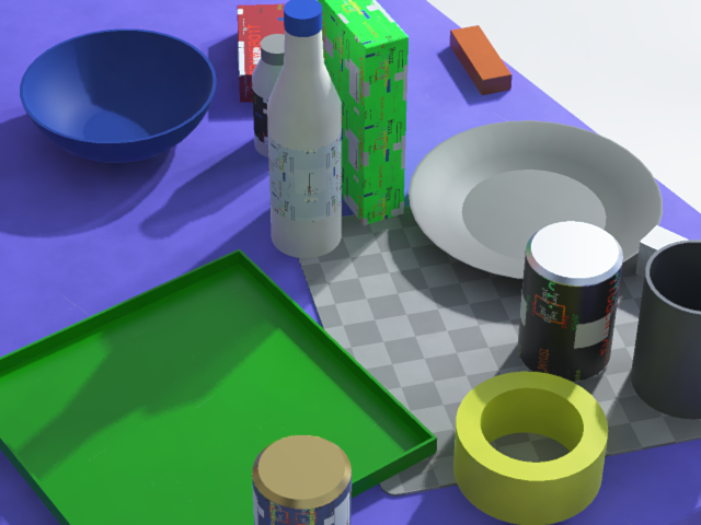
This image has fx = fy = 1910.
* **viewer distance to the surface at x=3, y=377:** 1.49 meters.
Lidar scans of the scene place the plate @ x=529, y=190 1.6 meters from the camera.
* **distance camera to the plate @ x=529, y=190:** 1.6 meters.
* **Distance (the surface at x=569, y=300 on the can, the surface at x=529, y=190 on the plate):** 0.24 meters.
